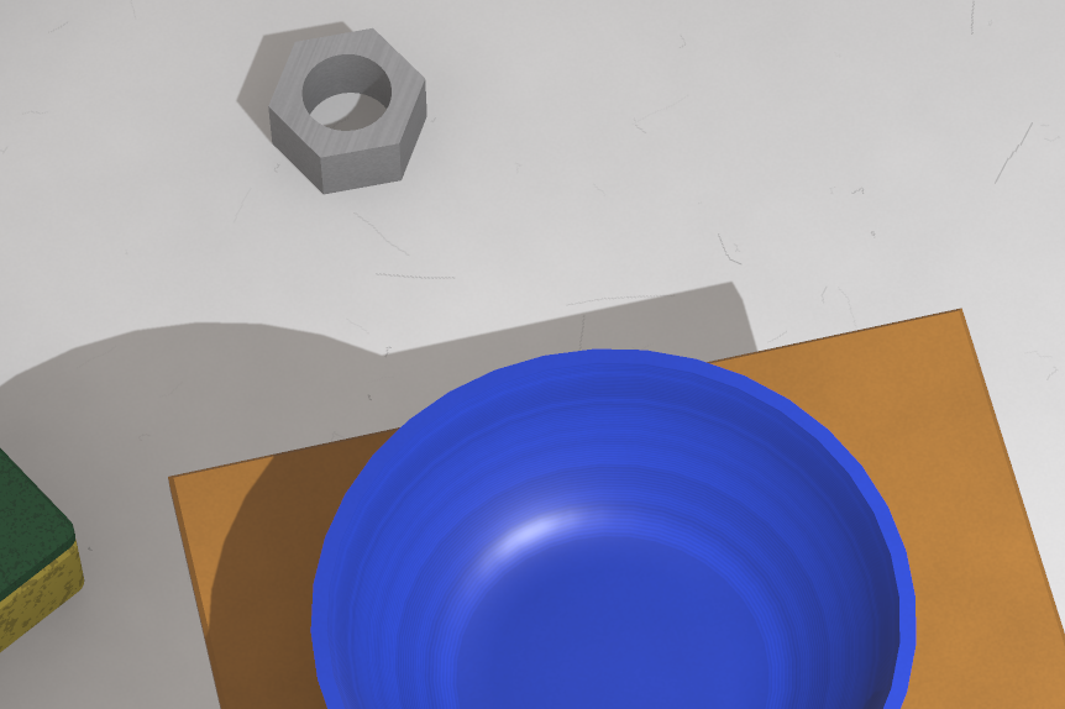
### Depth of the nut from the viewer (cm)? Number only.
114.6

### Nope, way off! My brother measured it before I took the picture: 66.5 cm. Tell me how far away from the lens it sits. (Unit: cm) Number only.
66.5

